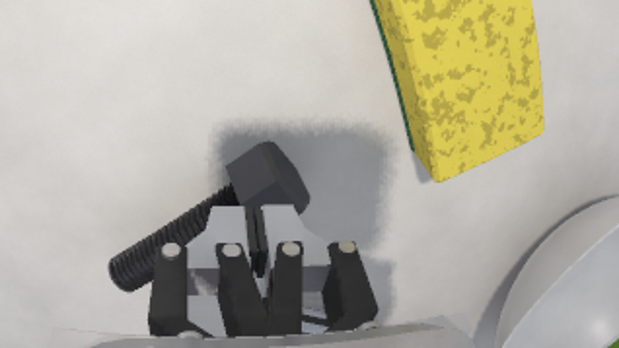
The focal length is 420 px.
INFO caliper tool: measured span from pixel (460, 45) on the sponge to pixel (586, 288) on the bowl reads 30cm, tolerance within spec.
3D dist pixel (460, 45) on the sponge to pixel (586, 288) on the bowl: 30cm
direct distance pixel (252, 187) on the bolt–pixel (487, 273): 20.7cm
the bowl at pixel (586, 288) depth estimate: 32.3cm
